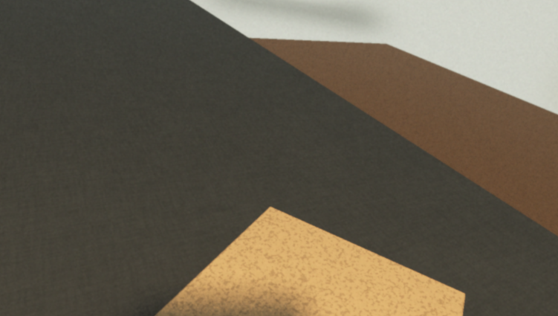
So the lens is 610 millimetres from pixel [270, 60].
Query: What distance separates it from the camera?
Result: 610 millimetres
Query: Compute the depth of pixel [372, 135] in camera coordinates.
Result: ~412 millimetres
